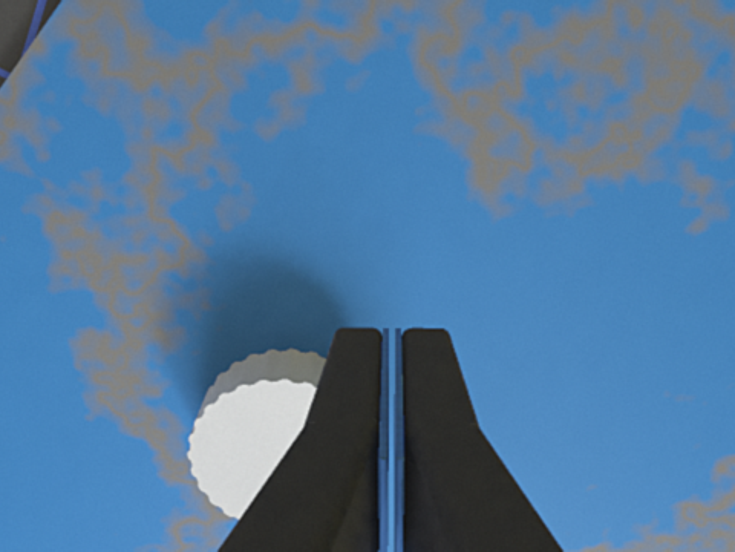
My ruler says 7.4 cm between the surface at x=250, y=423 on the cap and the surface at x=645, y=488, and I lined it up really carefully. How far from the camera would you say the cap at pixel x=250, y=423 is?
That's 11.5 cm.
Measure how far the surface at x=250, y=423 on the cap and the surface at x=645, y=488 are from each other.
7.4 cm
